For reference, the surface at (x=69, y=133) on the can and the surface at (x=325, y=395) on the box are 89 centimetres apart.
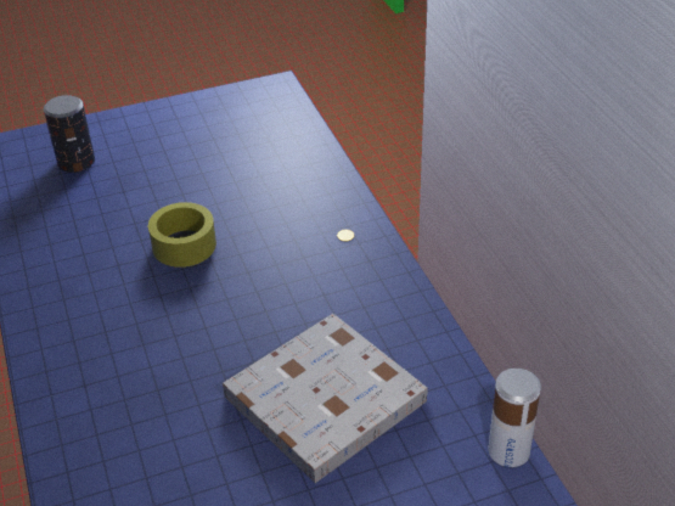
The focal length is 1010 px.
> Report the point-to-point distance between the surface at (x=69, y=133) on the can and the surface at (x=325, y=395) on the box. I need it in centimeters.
89 centimetres
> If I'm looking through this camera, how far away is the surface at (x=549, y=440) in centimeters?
Approx. 257 centimetres
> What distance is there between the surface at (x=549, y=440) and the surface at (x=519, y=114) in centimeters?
Approx. 85 centimetres
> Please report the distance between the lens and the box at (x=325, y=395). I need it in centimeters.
Approx. 170 centimetres
